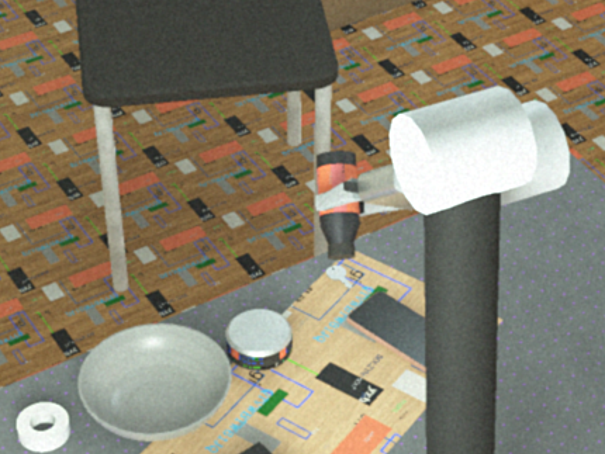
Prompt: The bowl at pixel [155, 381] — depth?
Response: 2.1m.

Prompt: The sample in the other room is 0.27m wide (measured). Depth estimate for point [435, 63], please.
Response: 3.64m.

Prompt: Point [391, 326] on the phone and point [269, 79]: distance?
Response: 0.79m.

